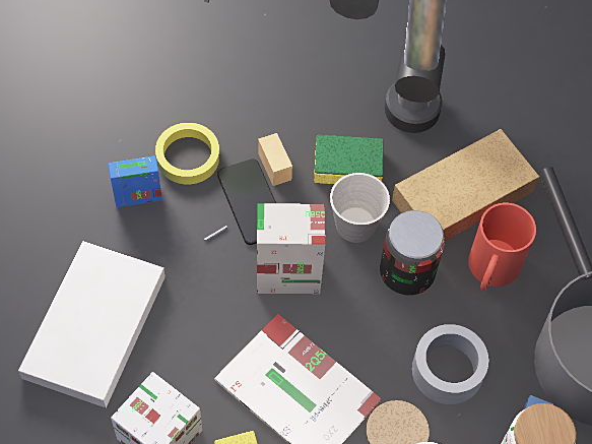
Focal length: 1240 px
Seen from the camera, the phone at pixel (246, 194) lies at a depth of 1.9 metres.
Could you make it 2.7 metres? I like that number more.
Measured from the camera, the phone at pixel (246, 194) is 1.9 metres away.
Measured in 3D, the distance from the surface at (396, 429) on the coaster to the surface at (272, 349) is 0.2 metres.
